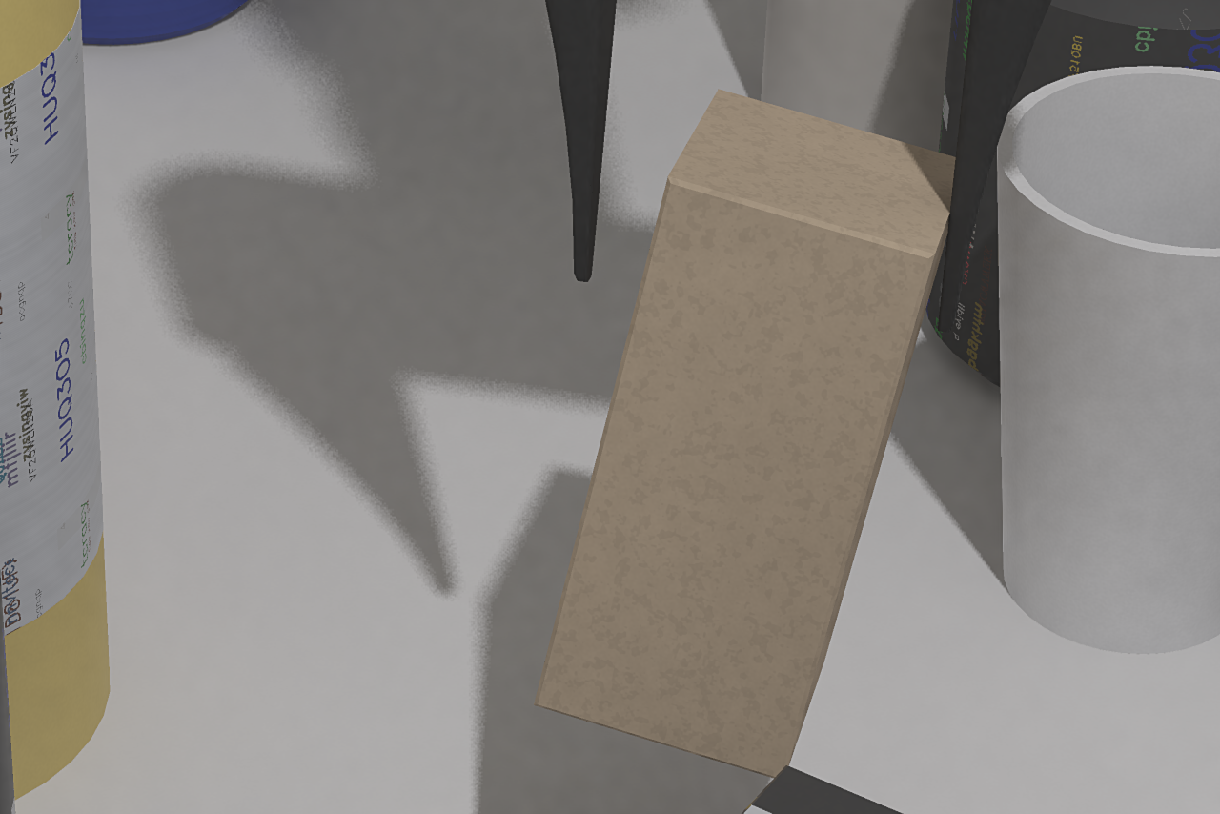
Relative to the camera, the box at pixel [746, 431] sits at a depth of 68 cm.
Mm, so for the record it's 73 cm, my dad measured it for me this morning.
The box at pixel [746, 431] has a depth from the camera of 73 cm.
